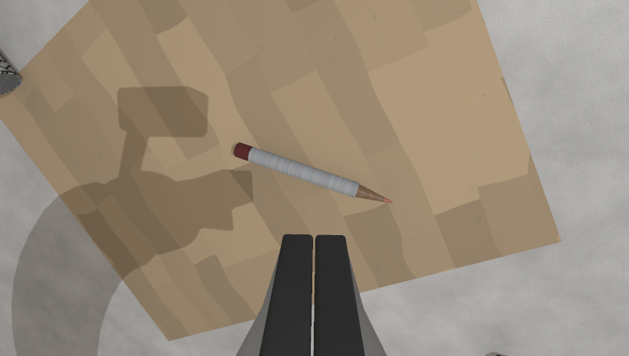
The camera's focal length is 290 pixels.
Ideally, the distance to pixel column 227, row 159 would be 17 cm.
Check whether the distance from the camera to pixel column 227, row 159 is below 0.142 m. no
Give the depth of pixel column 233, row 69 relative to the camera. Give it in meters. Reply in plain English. The camera sees pixel column 233, row 69 at a depth of 0.196 m.
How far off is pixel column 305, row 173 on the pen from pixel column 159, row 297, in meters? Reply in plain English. The distance from pixel column 305, row 173 on the pen to pixel column 159, row 297 is 0.218 m.
